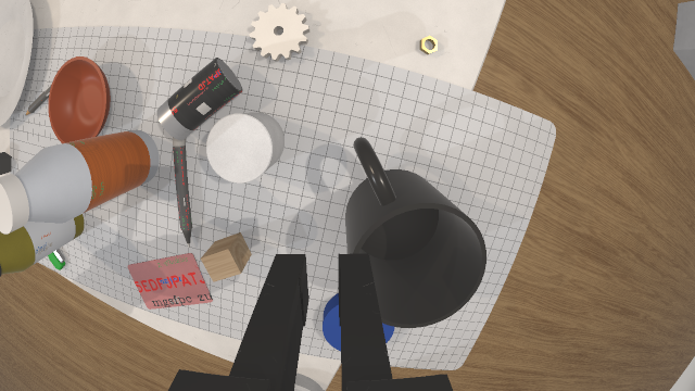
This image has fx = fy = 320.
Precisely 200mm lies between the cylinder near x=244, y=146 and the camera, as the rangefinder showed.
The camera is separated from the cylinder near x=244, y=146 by 200mm.
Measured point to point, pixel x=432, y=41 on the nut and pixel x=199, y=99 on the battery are 182mm apart.
